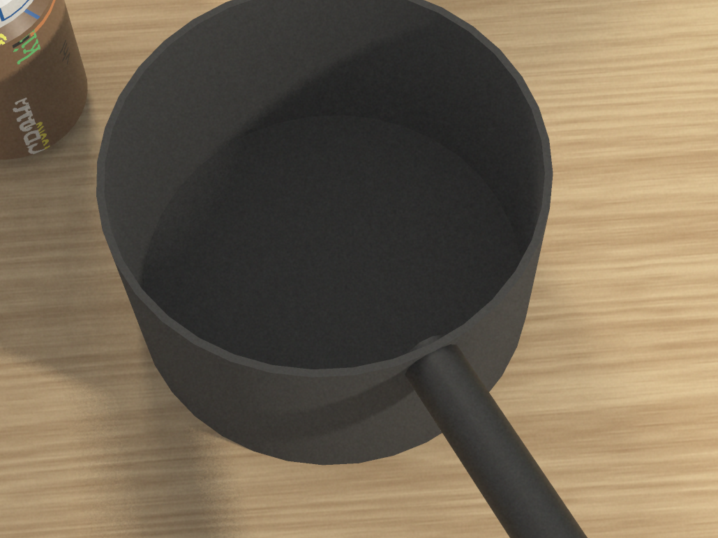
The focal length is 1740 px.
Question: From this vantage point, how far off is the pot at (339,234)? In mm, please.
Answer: Looks like 737 mm.

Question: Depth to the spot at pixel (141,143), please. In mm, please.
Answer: Its depth is about 694 mm.

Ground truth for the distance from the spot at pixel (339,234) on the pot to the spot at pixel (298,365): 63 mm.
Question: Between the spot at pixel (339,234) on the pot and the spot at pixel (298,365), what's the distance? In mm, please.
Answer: From what you told me, 63 mm.

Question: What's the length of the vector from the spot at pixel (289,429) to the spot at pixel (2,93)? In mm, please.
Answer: It comes to 186 mm.

